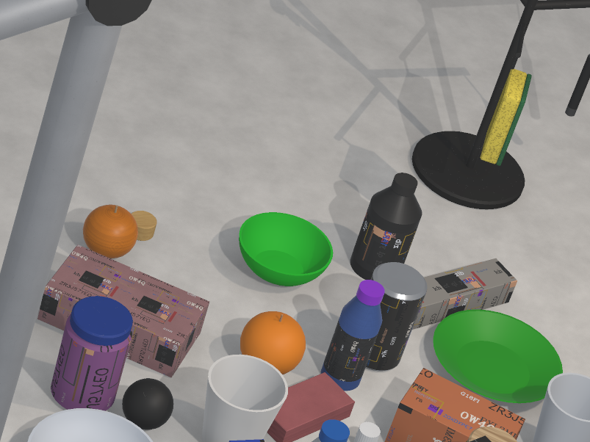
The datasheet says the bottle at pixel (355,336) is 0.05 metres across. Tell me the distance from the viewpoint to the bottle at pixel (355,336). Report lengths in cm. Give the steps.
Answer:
Real size ≈ 5.0 cm (as stated)
Endpoints: (335, 327), (375, 341)
Size in the image = √((375 − 335)² + (341 − 327)²) = 42 px
Focal length ≈ 2140 px
Depth = focal length × real size ÷ size in the image = 2140 × 5.0 ÷ 42 = 254.8 cm
